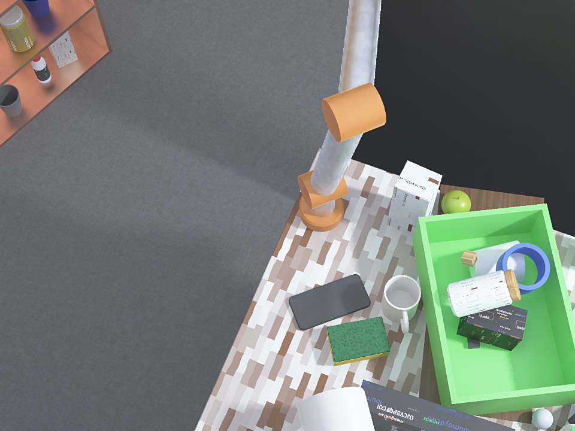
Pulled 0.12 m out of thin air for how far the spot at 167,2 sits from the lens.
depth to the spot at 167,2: 3.49 m
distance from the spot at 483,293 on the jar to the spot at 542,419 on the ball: 0.27 m
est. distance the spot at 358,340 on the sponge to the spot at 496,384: 0.29 m
